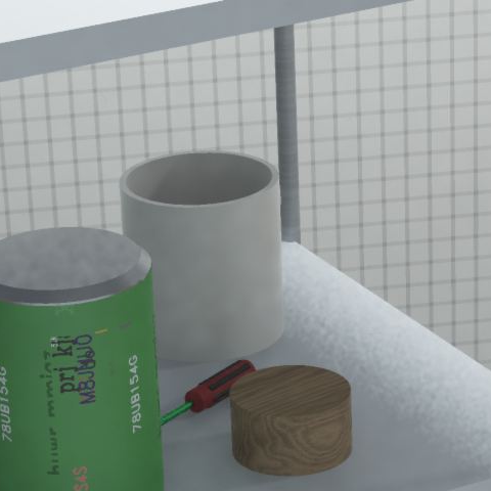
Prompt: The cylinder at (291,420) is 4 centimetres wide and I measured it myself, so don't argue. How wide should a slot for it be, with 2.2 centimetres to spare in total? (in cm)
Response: 6.2 centimetres

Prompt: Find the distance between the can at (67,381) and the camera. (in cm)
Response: 83.8 centimetres

